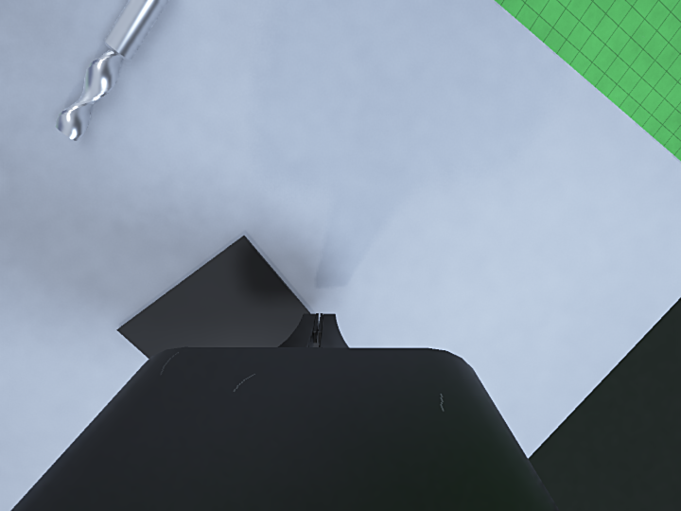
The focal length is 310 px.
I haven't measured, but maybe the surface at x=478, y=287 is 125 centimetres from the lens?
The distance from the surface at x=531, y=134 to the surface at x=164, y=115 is 18 centimetres.
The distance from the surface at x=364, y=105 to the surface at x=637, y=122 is 103 centimetres.
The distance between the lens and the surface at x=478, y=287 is 18 centimetres.
